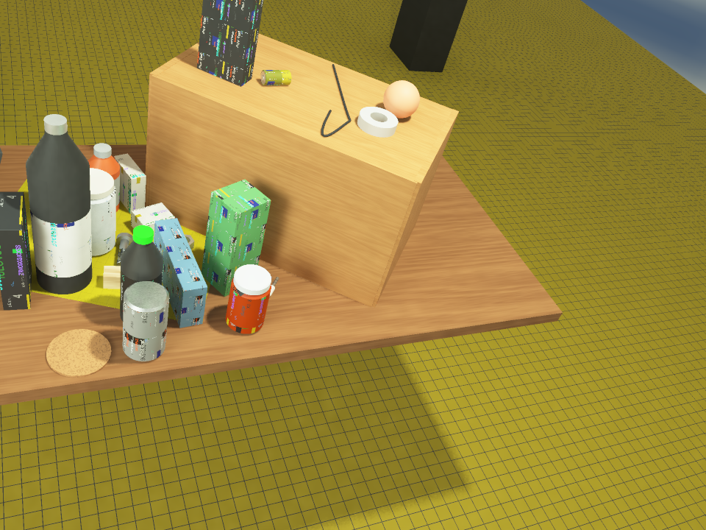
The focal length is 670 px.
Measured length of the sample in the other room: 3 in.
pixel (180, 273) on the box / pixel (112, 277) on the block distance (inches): 5
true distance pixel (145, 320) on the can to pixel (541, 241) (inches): 95
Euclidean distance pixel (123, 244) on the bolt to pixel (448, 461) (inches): 51
